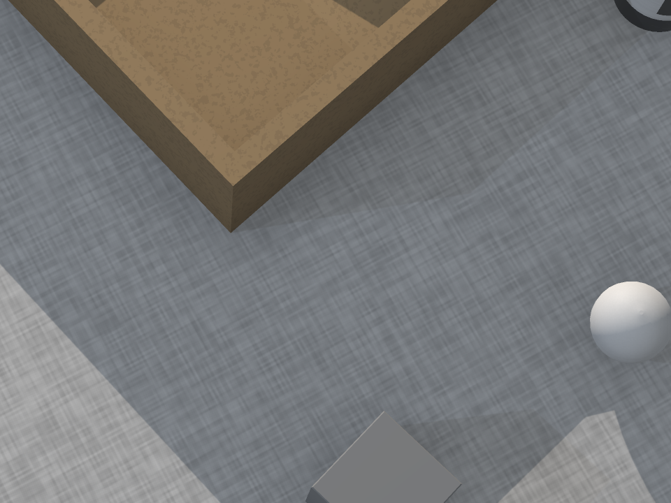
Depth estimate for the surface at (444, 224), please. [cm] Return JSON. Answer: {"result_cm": 85.5}
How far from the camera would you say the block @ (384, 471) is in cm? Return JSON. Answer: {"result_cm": 77}
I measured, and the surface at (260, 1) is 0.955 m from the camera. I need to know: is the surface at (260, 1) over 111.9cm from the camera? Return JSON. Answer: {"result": false}
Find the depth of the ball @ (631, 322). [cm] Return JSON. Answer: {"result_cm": 87.9}
